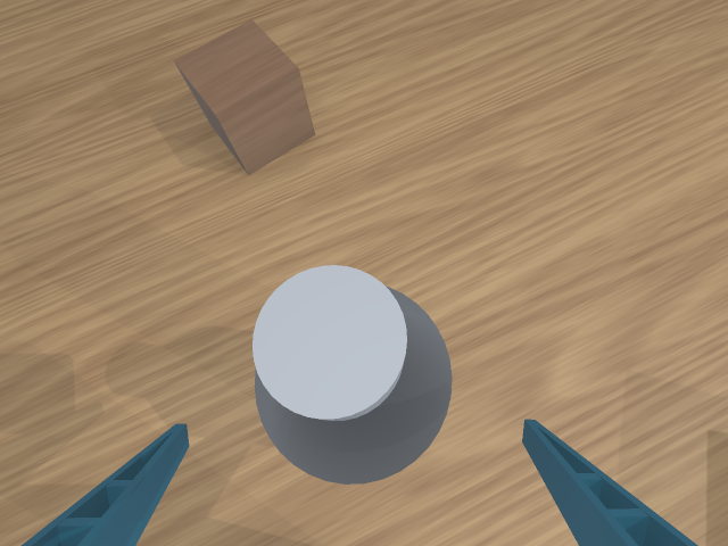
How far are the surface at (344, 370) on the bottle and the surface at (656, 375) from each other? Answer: approx. 235 mm
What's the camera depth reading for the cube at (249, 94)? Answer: approx. 246 mm
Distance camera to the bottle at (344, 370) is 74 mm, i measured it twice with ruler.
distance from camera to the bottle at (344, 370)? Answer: 74 mm
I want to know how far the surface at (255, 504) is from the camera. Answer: approx. 216 mm
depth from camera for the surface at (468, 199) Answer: approx. 280 mm
